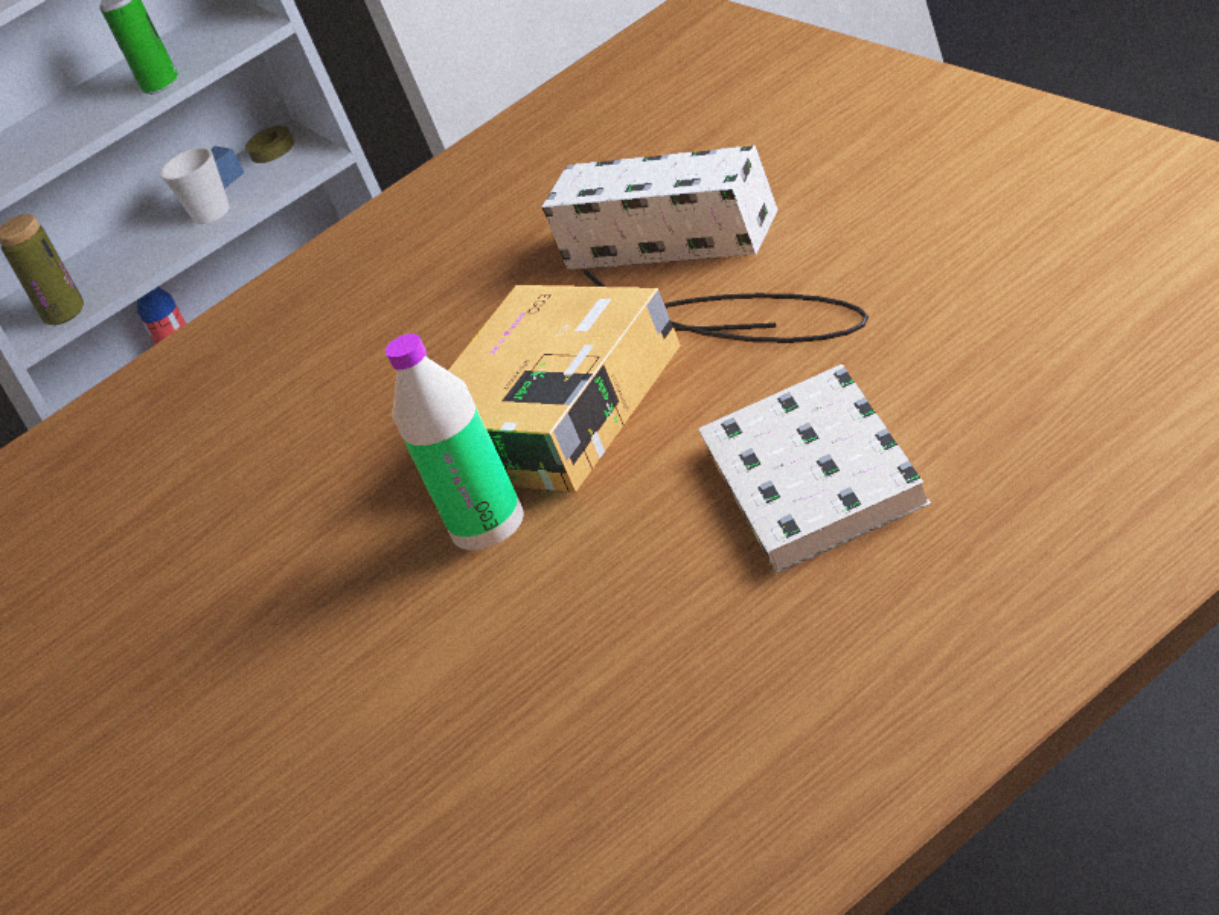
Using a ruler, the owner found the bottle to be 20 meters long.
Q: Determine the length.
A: That 20 meters doesn't fit this picture. I'd estimate 0.2 meters.
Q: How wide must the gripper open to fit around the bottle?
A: 0.06 meters
